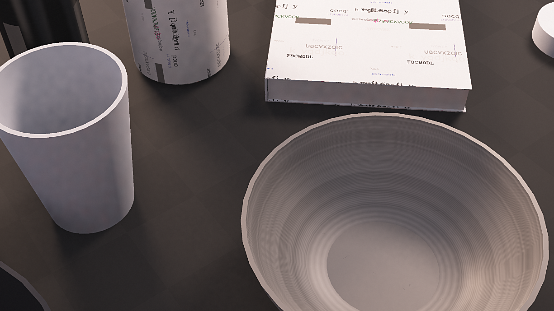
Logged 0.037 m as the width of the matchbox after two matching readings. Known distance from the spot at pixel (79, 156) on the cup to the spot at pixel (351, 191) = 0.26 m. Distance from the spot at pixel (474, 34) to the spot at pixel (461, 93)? 0.147 m
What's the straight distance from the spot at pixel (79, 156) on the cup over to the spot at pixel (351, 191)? 0.26 m
